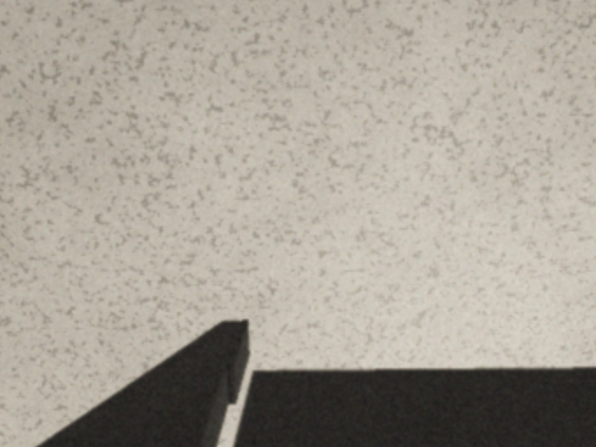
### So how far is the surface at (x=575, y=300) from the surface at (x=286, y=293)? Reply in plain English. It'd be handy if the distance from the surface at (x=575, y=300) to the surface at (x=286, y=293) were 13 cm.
It's about 14.7 cm.

